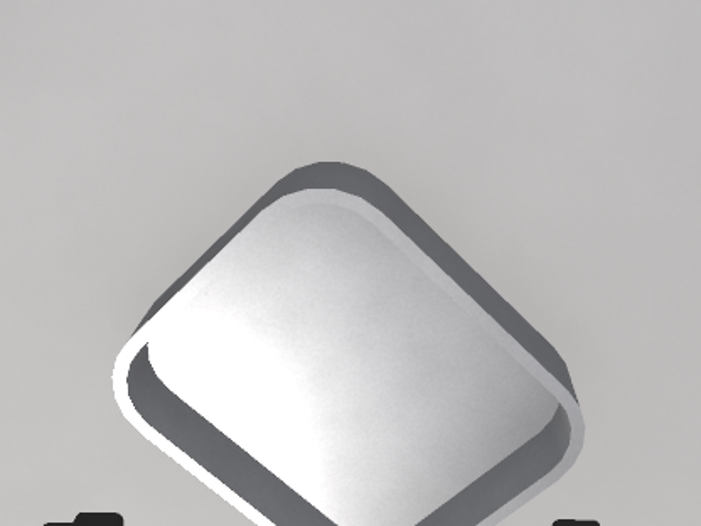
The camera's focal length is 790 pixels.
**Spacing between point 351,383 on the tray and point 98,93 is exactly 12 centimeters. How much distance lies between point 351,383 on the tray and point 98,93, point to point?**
It's 12 centimeters.

